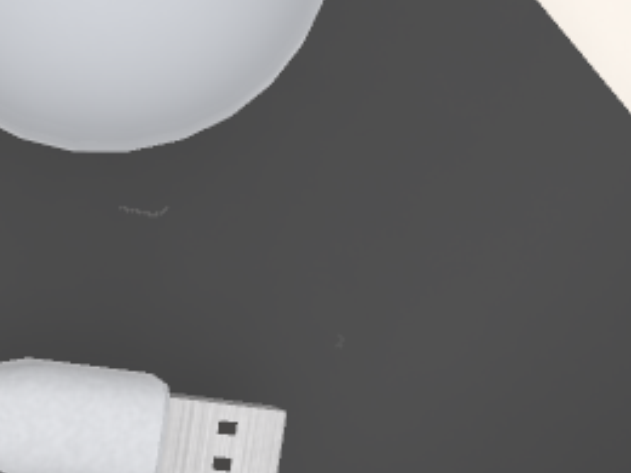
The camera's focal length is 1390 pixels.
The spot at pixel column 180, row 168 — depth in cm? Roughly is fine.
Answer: 14 centimeters
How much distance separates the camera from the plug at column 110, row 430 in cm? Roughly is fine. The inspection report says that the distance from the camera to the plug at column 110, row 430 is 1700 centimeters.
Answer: That 1700 centimeters doesn't fit this picture. I'd estimate 13 centimeters.
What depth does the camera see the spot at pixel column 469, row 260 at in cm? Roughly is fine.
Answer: 15 centimeters
